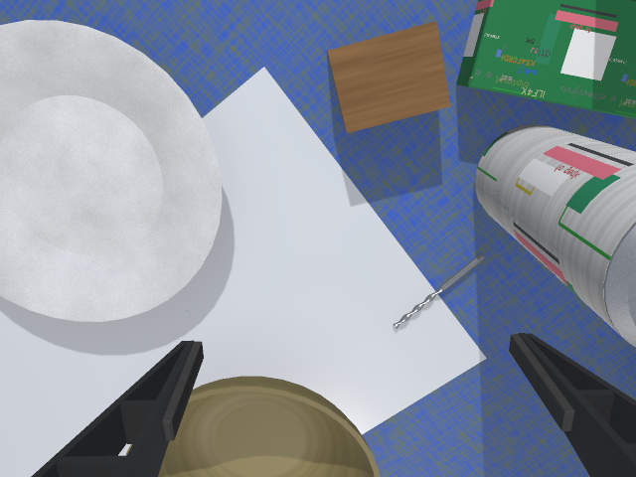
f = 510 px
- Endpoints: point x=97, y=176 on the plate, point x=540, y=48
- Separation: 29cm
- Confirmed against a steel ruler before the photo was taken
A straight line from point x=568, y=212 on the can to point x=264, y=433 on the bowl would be 30cm long.
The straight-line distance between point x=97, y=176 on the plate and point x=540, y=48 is 29cm.
